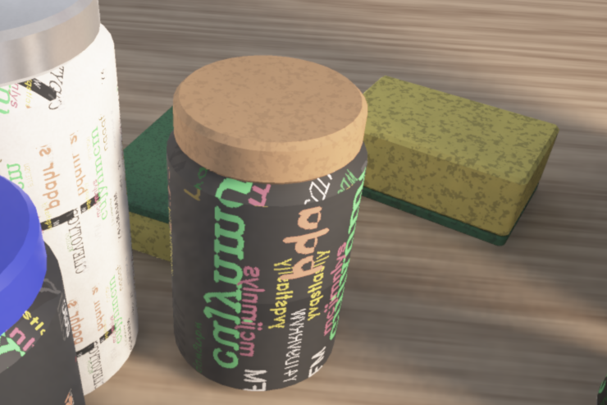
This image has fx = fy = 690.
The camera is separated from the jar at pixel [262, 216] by 22 cm.
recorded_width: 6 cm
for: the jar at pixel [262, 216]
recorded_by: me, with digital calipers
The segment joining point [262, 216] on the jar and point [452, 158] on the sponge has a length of 15 cm.
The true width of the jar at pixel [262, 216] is 6 cm.
